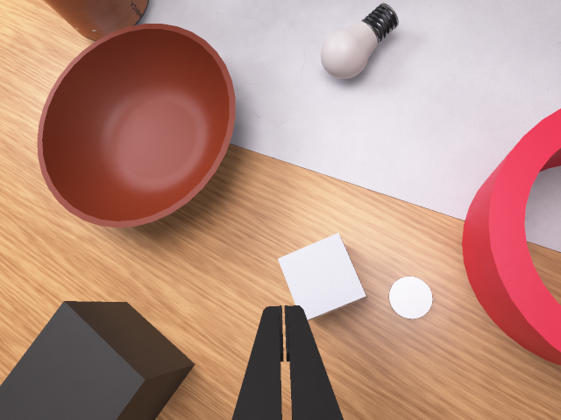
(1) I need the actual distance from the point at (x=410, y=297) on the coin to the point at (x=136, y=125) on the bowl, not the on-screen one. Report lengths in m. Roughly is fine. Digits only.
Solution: 0.17
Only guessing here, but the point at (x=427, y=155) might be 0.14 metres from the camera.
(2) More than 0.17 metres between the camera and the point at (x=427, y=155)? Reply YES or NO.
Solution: YES
